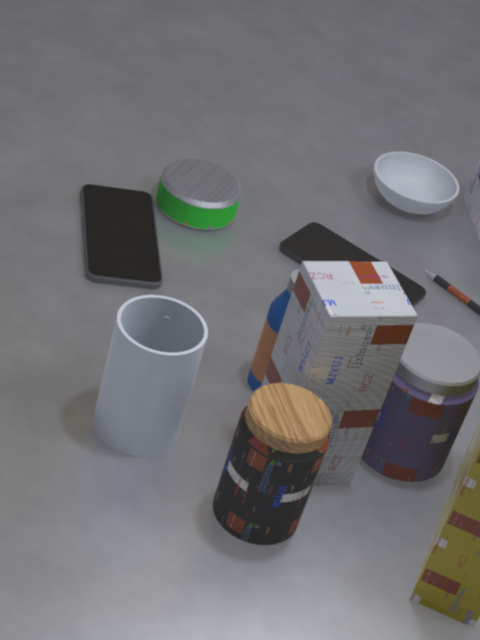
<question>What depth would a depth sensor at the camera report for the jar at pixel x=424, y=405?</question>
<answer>~122.3 centimetres.</answer>
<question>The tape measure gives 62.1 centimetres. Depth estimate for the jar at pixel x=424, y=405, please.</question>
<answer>62.1 centimetres.</answer>
